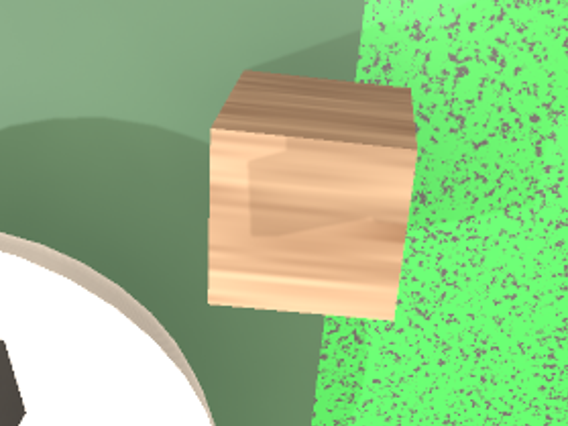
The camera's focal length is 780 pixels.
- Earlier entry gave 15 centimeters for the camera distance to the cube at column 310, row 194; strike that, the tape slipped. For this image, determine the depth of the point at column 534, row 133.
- The camera is 19.5 centimeters from the point at column 534, row 133.
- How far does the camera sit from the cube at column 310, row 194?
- 16.3 centimeters from the camera.
